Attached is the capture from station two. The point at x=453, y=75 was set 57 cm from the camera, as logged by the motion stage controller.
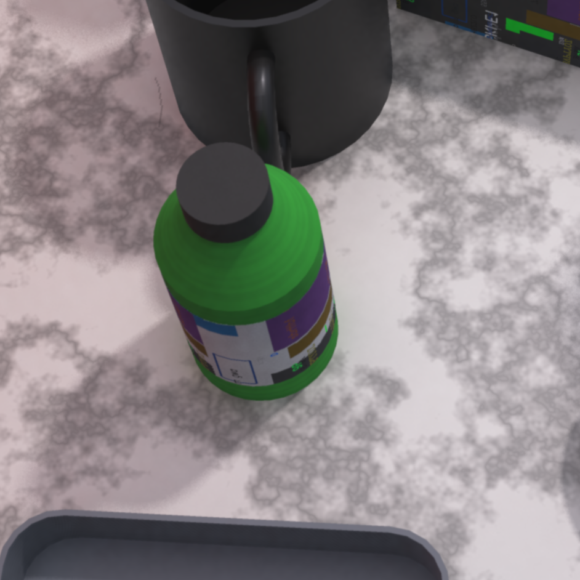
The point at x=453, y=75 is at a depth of 57 cm.
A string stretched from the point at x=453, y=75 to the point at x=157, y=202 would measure 11 cm.
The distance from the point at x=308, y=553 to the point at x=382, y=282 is 10 cm.
